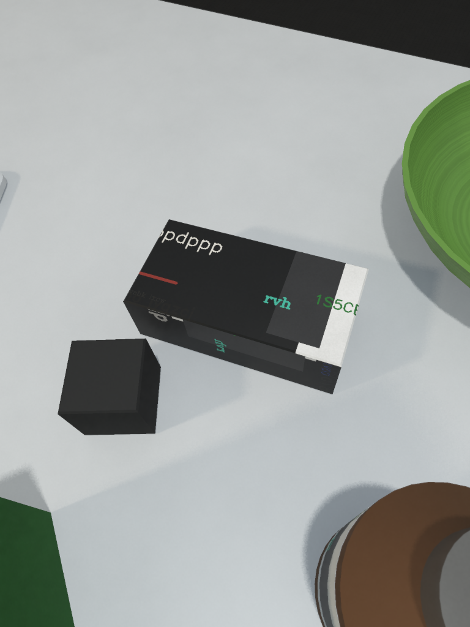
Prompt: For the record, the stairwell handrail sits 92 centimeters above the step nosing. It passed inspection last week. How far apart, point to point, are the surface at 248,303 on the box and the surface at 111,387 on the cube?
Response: Close to 7.2 centimeters.

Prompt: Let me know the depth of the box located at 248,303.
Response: That's 21.6 centimeters.

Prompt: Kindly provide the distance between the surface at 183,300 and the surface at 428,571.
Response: Just about 15.1 centimeters.

